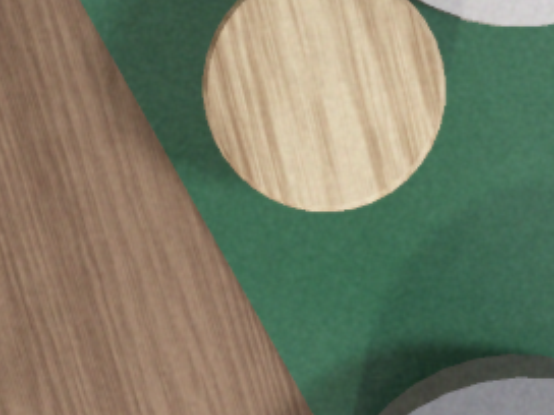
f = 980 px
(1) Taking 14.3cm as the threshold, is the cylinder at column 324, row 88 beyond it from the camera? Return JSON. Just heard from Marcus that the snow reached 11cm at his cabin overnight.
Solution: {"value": true}
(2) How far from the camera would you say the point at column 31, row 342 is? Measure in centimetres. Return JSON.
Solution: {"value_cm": 26}
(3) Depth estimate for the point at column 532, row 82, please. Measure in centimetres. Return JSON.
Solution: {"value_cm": 23.5}
